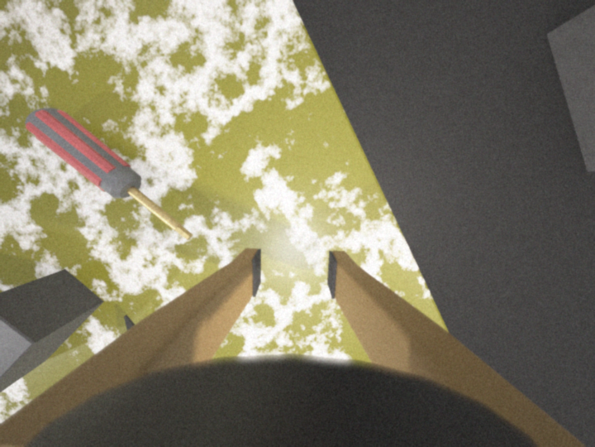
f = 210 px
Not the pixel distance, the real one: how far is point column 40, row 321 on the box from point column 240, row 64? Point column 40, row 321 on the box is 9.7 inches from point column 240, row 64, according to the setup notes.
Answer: 9.7 inches.
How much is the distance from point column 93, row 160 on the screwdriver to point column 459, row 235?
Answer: Approx. 64.6 inches.
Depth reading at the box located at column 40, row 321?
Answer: Approx. 6.3 inches.
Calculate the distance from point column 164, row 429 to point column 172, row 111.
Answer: Approx. 8.2 inches.
